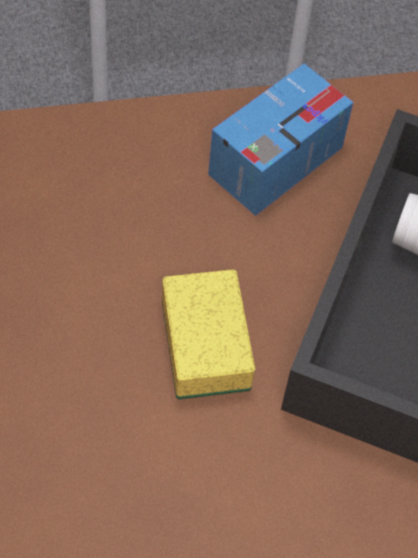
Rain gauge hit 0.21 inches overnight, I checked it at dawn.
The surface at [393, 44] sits 98 inches from the camera.
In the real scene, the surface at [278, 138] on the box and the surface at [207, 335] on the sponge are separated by 8 inches, point to point.
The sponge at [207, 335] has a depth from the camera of 39 inches.
